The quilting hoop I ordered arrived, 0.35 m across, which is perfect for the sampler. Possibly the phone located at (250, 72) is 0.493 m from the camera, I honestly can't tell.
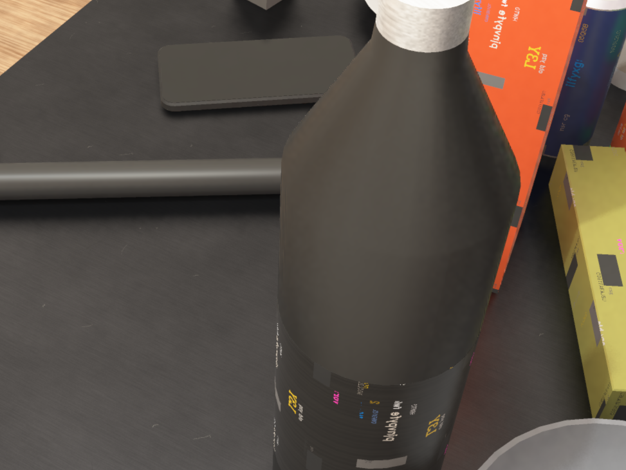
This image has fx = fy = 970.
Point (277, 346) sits 0.427 m from the camera.
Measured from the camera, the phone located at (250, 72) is 0.752 m away.
